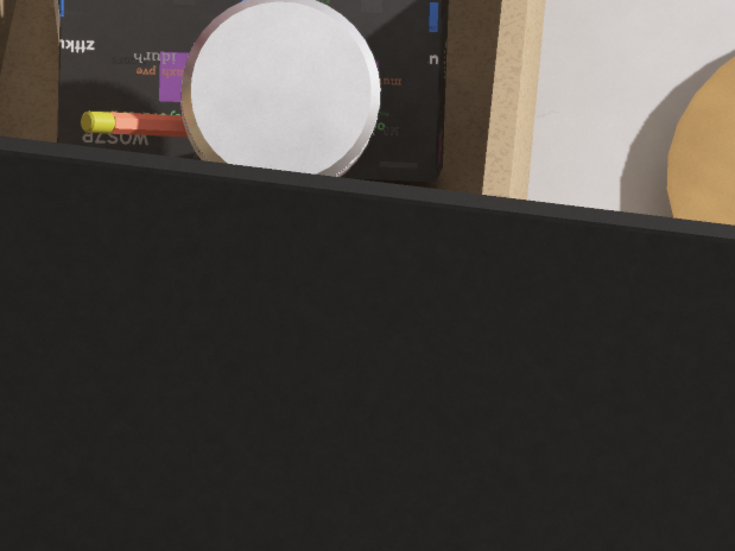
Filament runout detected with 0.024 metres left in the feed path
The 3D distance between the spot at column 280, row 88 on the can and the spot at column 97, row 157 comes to 0.6 metres.
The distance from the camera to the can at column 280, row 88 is 2.01 metres.
